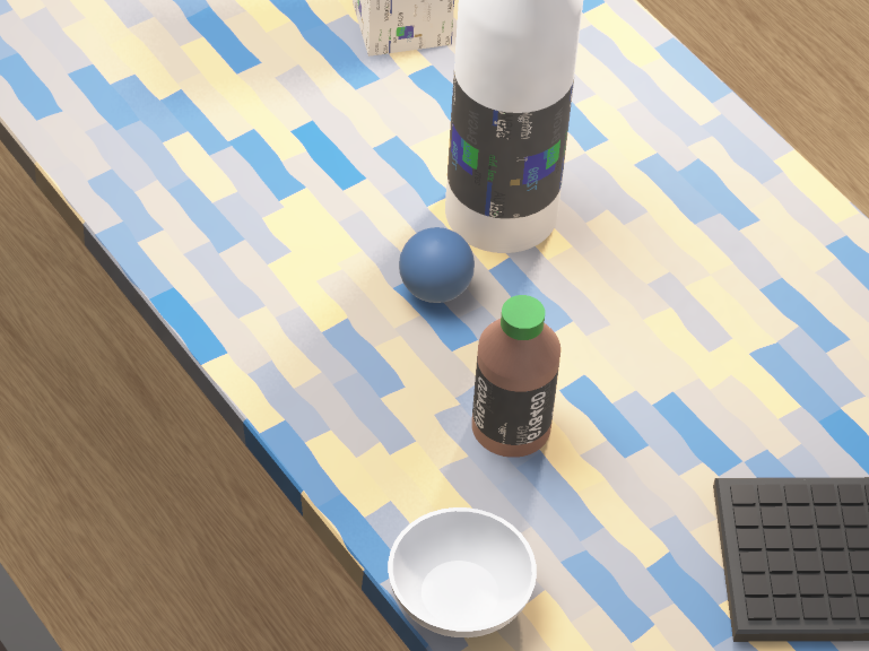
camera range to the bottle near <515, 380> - 1.78 m.
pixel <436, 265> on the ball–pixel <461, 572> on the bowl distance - 0.25 m.
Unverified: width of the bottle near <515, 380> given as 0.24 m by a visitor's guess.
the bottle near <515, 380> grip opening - 0.06 m.
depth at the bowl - 1.79 m.
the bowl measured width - 0.1 m.
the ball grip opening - 0.06 m.
